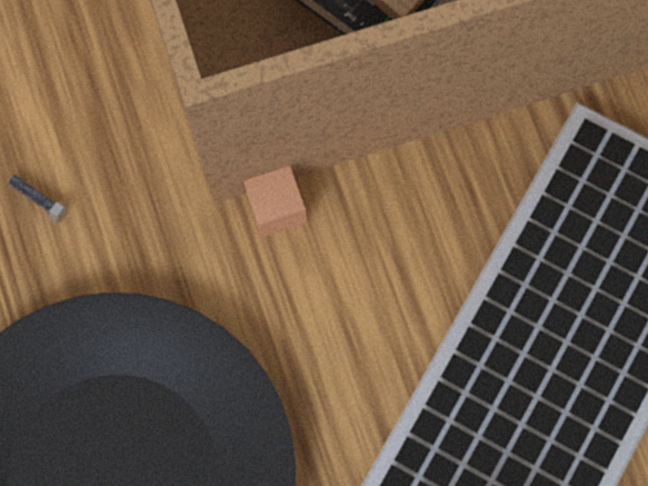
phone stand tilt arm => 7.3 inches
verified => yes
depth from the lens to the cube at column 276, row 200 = 36.5 inches
